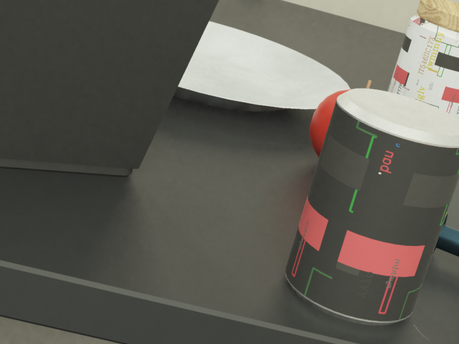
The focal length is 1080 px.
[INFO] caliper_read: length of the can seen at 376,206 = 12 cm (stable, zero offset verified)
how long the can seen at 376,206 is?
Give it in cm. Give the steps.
True span = 12.0 cm (given)
No estimate is needed, so the answer is 12.0 cm.
